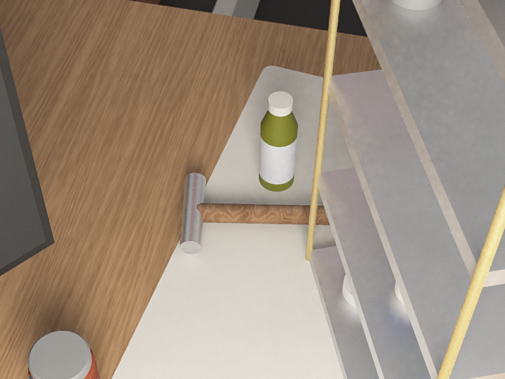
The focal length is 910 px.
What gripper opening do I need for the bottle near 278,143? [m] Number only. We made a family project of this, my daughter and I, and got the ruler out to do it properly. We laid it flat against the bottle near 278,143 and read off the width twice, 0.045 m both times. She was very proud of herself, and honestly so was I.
0.045
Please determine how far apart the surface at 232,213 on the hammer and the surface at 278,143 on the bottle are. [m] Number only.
0.105
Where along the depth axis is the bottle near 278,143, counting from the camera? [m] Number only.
1.127
